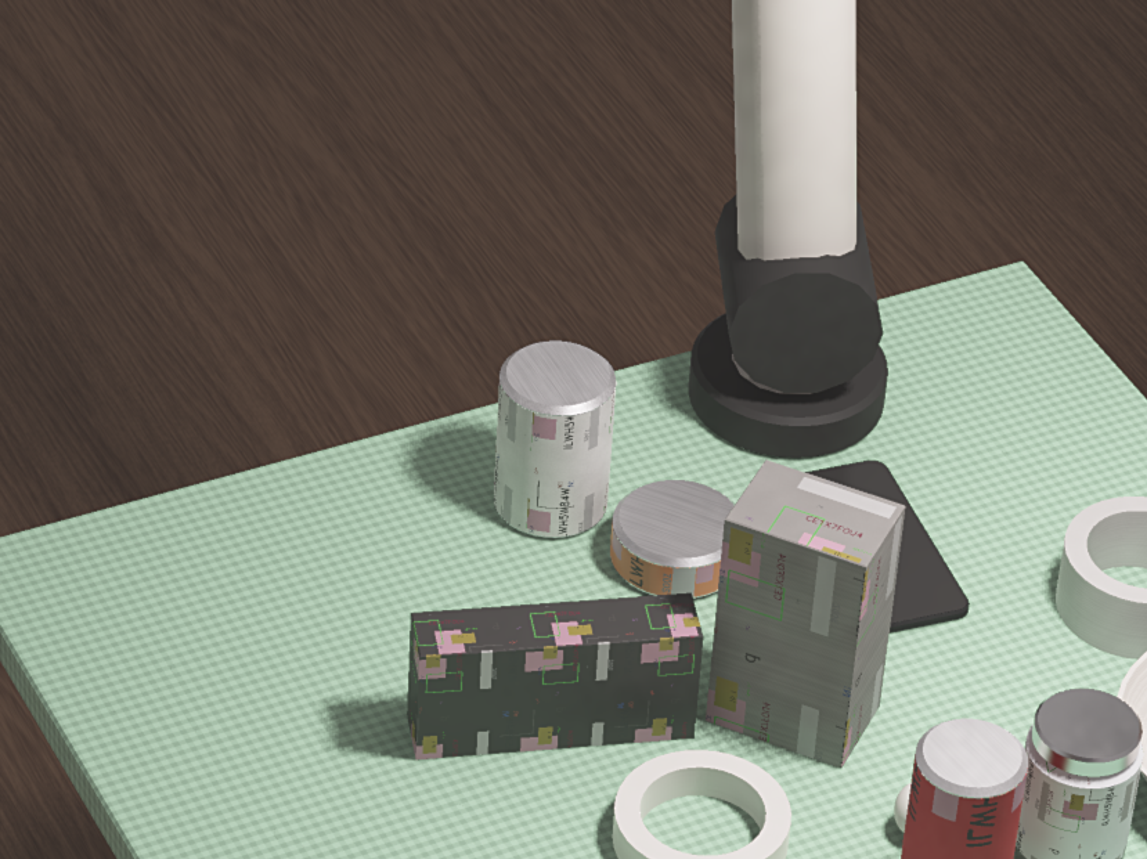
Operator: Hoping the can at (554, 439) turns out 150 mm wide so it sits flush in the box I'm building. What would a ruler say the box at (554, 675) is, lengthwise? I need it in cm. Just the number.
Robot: 18
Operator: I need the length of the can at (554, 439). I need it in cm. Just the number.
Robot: 13
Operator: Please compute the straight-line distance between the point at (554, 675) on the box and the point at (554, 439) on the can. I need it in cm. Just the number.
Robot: 20
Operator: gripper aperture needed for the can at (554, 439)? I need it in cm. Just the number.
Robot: 7
